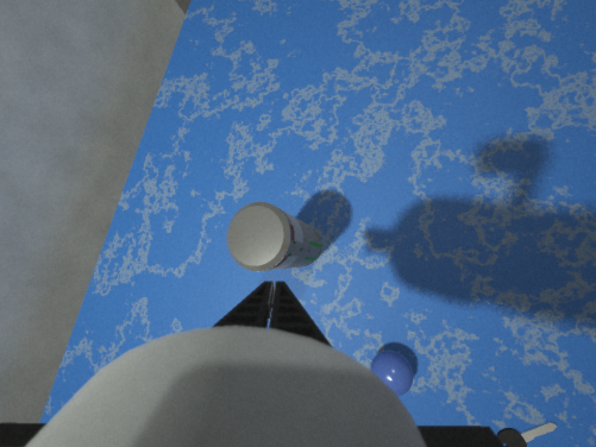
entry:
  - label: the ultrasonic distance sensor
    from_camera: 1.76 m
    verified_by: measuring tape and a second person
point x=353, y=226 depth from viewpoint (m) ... 0.31
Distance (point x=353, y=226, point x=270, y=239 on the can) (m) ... 0.15
